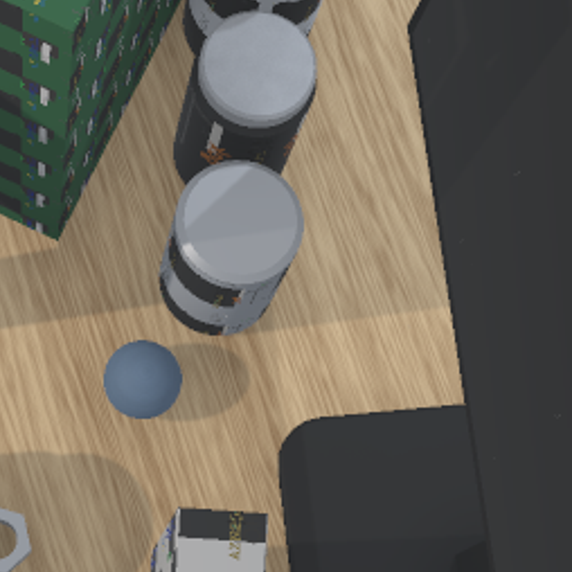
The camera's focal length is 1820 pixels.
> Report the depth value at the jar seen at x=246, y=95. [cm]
92.1 cm.
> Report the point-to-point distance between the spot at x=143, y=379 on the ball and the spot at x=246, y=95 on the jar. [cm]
16.8 cm.
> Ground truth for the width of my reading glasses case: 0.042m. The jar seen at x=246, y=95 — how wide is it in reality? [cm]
6.3 cm.
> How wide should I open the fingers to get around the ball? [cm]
4.1 cm.
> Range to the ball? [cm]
97.2 cm.
